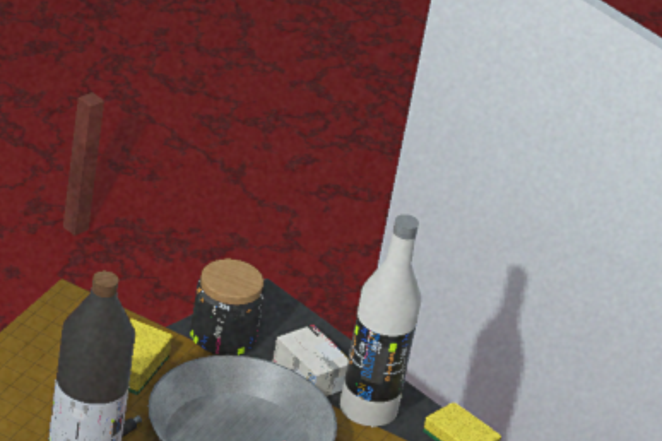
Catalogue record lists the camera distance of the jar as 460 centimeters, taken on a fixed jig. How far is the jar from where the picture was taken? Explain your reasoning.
Depth = 460.0 cm (as stated)
There's nothing to calculate: the depth is 460.0 cm.
